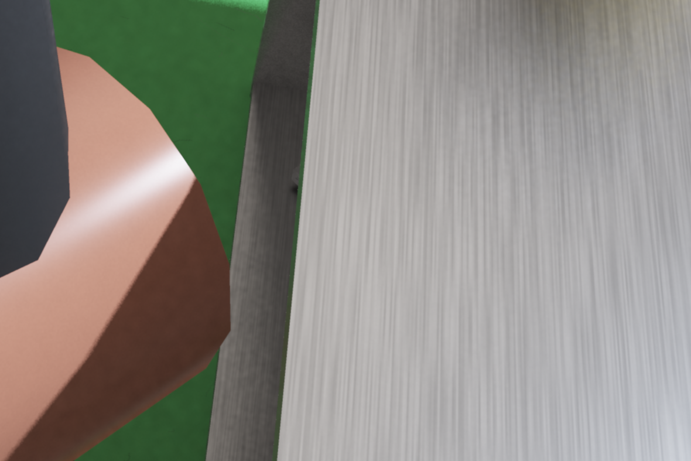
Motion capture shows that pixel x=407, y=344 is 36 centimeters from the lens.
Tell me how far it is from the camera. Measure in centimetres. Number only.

36

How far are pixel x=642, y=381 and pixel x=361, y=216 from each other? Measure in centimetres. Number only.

7.1

